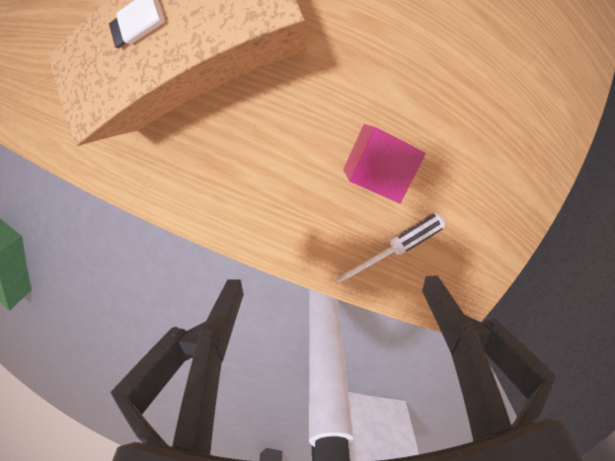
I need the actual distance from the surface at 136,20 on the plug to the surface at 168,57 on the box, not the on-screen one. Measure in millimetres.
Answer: 34 millimeters.
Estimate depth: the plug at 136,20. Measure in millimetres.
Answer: 110 millimeters.
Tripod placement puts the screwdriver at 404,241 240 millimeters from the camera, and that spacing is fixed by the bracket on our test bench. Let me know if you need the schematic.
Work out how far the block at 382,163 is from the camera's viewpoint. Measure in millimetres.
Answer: 185 millimeters.
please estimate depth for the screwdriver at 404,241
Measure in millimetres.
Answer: 240 millimeters.
